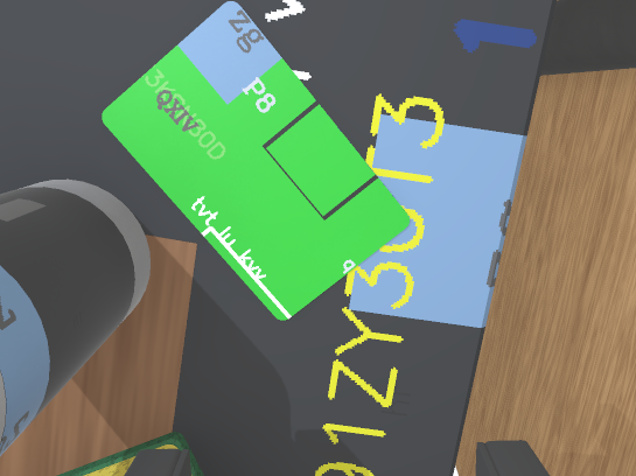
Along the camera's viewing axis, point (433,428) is 19.5 cm out.
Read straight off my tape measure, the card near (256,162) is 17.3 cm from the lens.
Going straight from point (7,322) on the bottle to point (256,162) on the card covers 8.6 cm.
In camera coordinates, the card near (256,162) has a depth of 17.3 cm.
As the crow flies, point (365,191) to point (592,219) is 61.4 cm.
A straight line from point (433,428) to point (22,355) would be 13.5 cm long.
